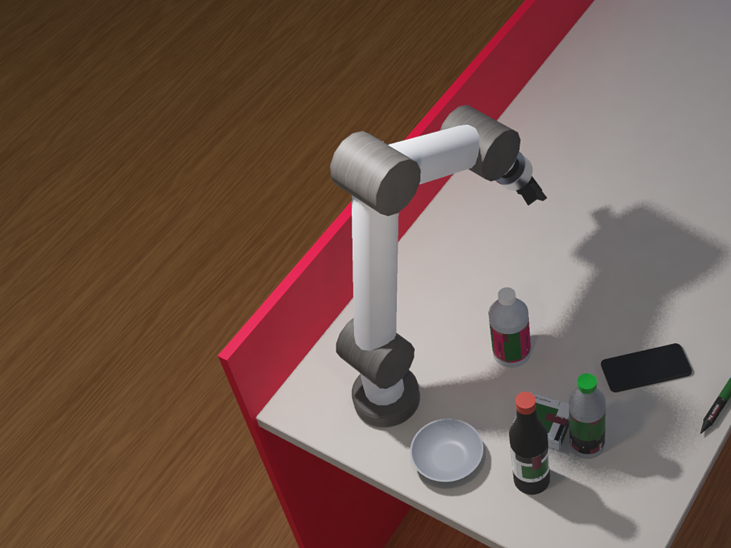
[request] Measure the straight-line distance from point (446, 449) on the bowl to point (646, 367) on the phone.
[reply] 0.38 m
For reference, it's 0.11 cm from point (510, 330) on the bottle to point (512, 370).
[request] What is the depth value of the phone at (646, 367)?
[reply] 1.94 m
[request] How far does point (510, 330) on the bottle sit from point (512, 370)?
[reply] It looks closer to 0.11 m, so I'd double-check that 0.11 cm.
